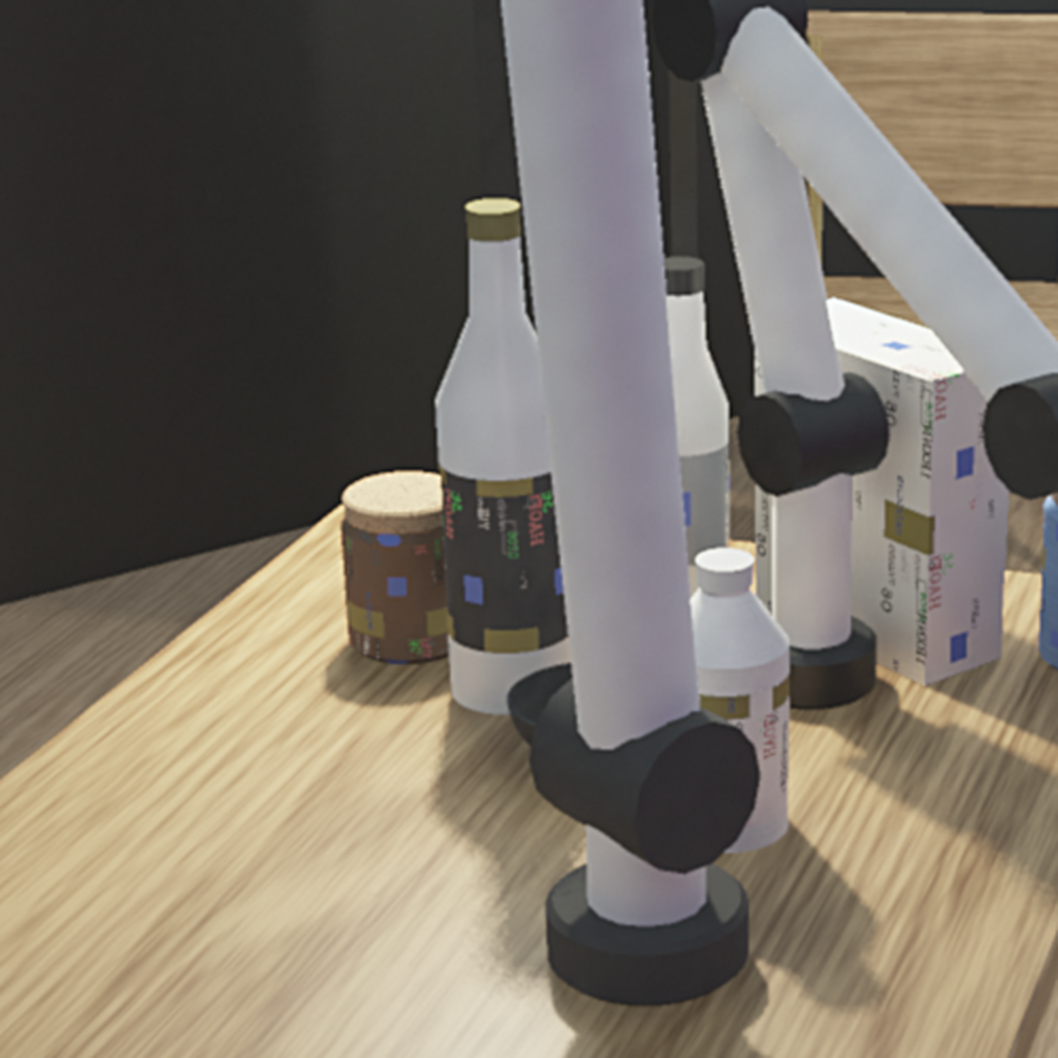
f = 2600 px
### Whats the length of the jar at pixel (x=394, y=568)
About 12 cm

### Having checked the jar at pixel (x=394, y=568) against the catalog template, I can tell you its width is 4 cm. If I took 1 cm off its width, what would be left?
3 cm

